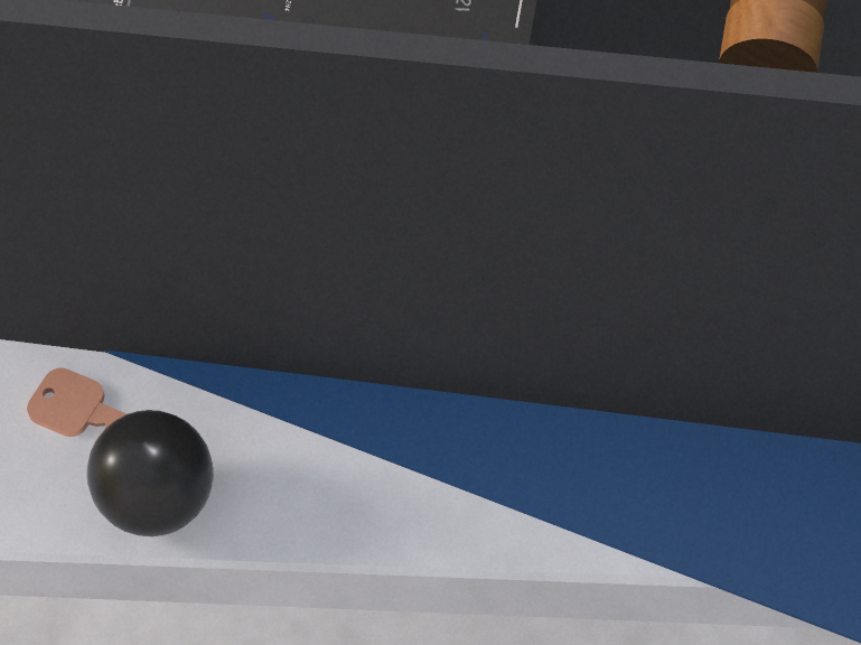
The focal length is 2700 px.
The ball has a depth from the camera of 0.829 meters.
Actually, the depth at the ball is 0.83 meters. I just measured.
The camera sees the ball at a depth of 0.83 meters.
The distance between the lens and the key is 0.887 meters.
